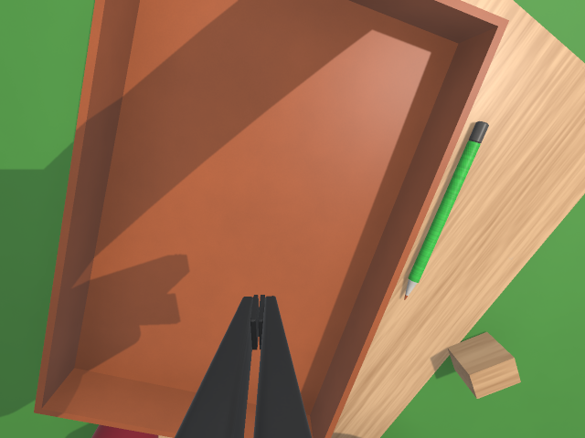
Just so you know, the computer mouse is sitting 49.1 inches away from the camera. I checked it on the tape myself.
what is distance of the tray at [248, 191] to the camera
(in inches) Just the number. 9.3
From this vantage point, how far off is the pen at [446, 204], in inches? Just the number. 9.6
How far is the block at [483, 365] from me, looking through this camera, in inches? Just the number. 10.2
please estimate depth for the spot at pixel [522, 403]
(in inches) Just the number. 12.3
